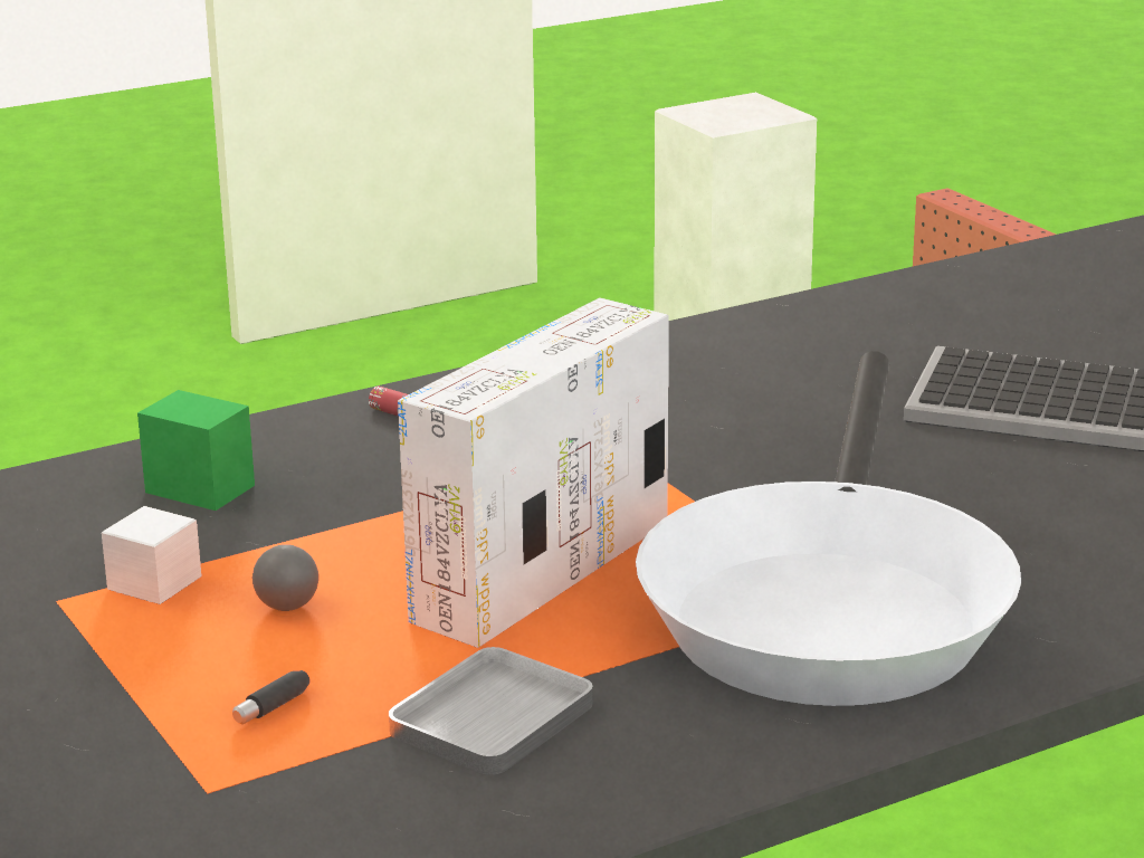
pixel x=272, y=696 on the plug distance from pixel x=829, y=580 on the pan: 0.38 m
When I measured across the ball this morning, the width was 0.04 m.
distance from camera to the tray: 1.29 m
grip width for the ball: 0.04 m
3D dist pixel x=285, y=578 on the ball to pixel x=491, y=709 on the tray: 0.17 m
